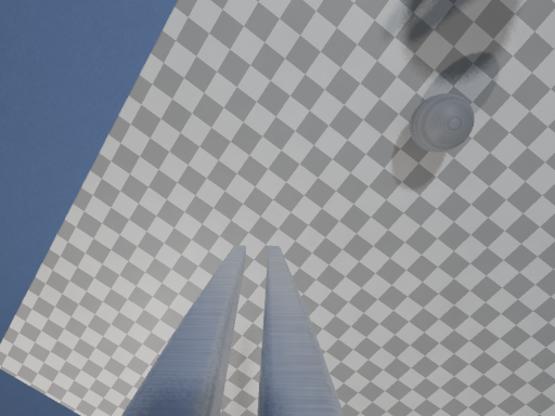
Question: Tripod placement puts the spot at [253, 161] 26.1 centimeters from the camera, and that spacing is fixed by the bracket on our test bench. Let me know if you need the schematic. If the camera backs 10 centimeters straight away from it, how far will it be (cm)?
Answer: 36.1 centimeters

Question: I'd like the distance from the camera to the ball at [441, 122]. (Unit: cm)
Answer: about 20.2 centimeters

